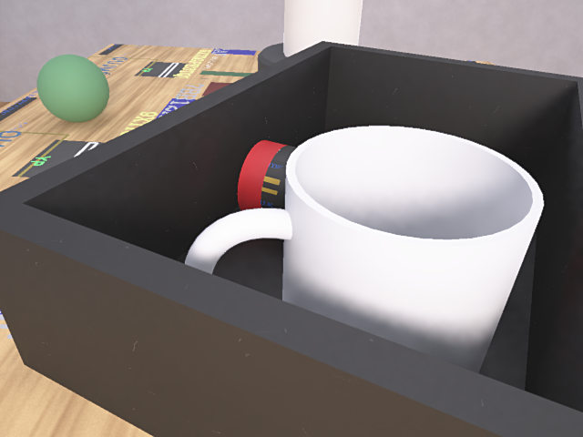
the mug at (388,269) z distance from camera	0.13 m
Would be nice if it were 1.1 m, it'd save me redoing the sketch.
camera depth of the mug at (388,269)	0.13 m
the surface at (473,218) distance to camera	0.18 m
